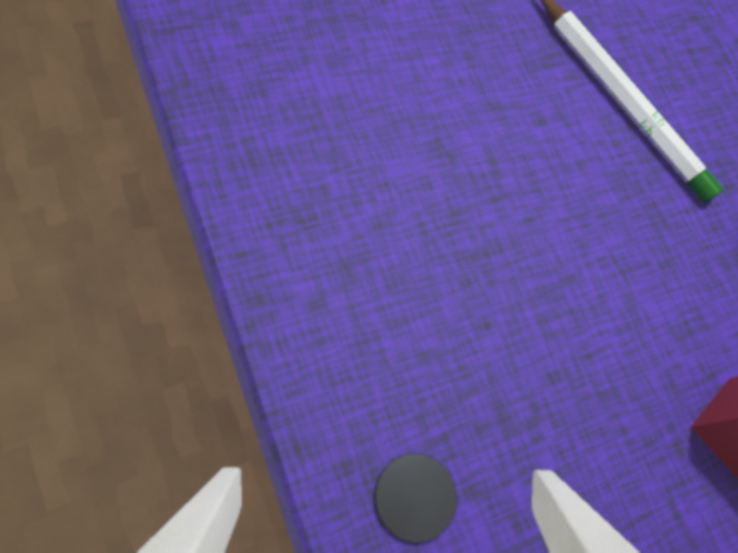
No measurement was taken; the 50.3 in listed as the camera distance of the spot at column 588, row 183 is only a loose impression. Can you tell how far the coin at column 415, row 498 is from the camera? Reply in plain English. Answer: 7.7 in or so.
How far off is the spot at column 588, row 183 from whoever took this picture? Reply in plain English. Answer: Looks like 10 in.
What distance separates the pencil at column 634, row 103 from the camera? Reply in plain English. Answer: Maybe 10.4 in.
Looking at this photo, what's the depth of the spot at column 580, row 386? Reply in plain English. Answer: Somewhere near 8.8 in.
